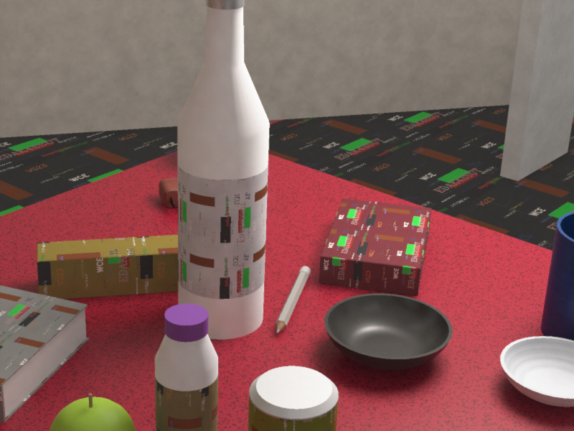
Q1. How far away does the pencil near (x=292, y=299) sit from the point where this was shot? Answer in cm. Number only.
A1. 99.1

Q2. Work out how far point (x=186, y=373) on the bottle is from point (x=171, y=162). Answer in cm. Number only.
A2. 59.4

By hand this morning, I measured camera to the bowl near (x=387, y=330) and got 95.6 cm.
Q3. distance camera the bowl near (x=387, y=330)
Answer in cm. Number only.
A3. 95.6

